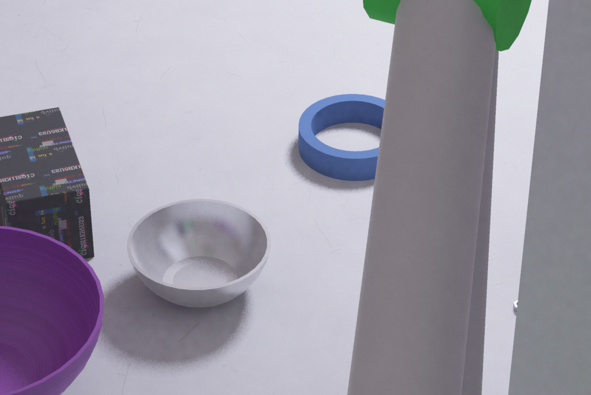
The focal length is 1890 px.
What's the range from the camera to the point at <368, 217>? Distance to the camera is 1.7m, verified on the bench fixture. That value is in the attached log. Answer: 1.7m
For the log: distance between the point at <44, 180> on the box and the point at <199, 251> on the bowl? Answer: roughly 0.15m
